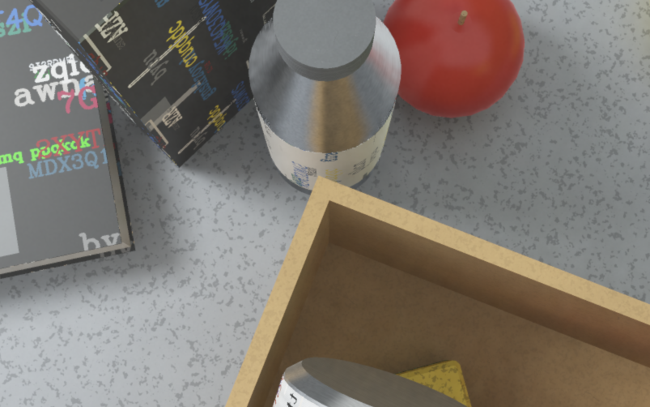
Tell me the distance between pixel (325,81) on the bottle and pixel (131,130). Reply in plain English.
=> The distance is about 6.6 inches.
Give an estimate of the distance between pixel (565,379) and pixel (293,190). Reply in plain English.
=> About 5.8 inches.
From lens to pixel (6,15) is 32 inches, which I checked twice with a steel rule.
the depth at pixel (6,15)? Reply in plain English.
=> That's given as 32 inches.
